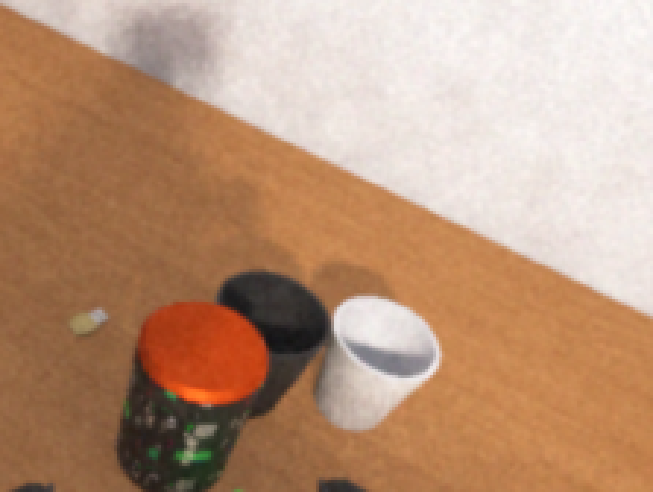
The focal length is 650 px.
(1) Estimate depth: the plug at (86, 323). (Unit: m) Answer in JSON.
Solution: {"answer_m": 0.46}
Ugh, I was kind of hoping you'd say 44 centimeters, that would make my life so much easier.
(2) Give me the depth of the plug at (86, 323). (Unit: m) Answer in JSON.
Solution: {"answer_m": 0.46}
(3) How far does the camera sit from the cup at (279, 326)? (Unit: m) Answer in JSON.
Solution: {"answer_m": 0.475}
